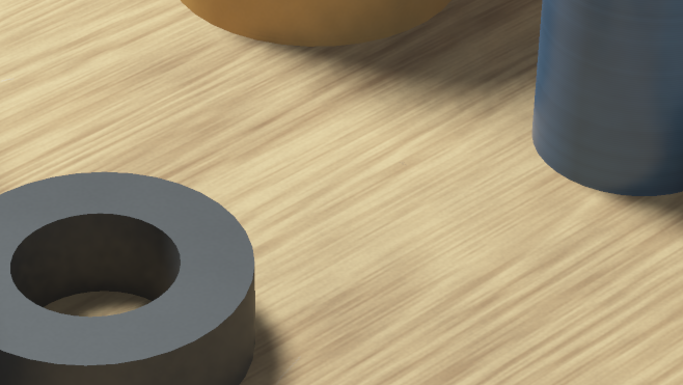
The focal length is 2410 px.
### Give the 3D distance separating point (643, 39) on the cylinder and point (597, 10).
About 11 mm.

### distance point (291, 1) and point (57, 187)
Looks like 95 mm.

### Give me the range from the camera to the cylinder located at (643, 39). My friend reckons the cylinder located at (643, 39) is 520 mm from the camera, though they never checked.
Depth: 481 mm.

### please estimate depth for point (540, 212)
Looks like 498 mm.

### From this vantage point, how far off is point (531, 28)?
About 556 mm.

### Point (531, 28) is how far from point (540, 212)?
About 71 mm, straight-line.

